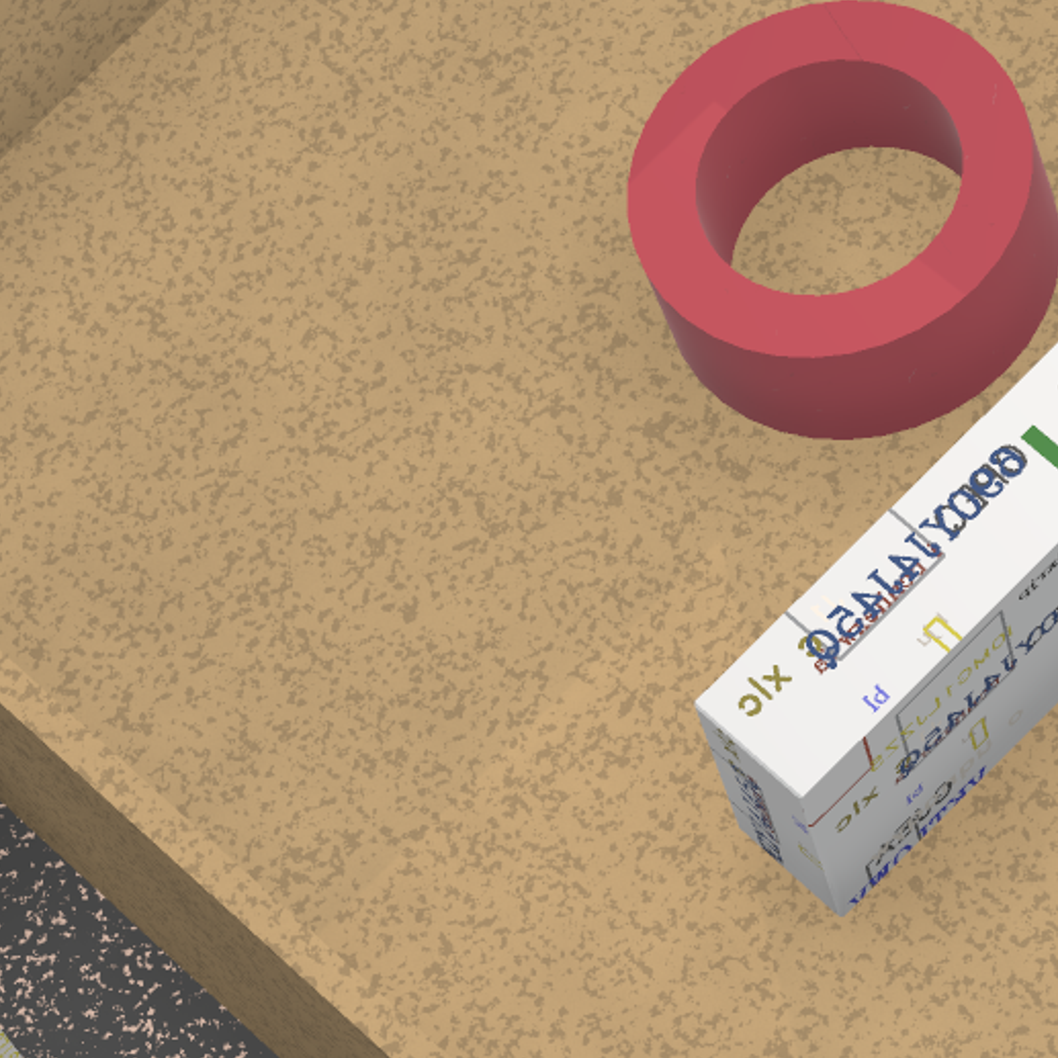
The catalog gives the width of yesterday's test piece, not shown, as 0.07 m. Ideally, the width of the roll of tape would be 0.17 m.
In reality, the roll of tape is 0.11 m wide.
